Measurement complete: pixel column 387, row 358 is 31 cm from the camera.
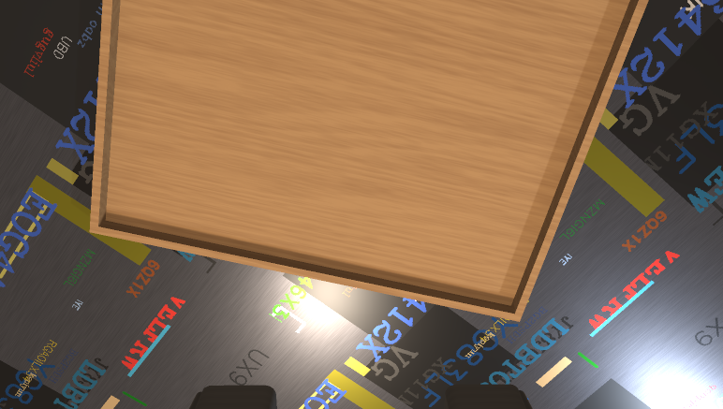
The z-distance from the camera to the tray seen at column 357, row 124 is 26 cm.
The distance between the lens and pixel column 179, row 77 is 25 cm.
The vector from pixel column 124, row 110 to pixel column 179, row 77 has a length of 3 cm.
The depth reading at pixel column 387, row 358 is 31 cm.
